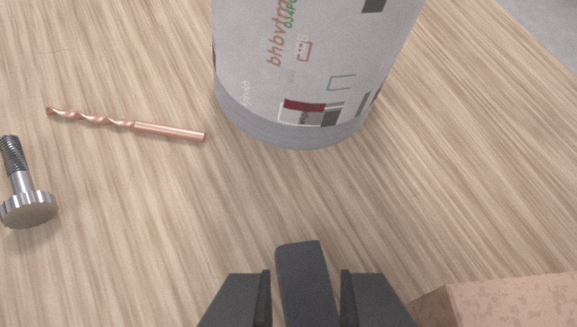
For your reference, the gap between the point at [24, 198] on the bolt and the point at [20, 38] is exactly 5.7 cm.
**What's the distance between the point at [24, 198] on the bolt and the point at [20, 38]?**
5.7 cm.

